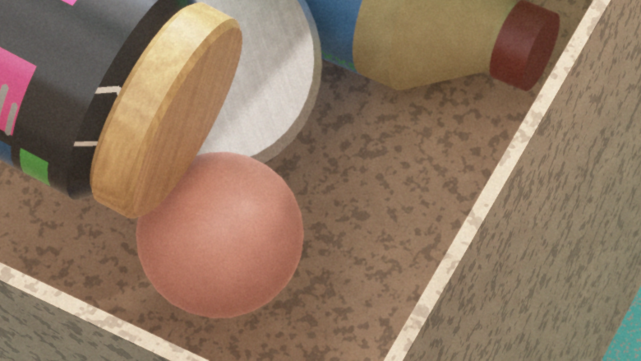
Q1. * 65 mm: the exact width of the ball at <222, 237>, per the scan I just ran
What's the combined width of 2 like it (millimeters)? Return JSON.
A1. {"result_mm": 130}

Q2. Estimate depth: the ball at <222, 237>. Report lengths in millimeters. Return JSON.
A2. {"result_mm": 897}

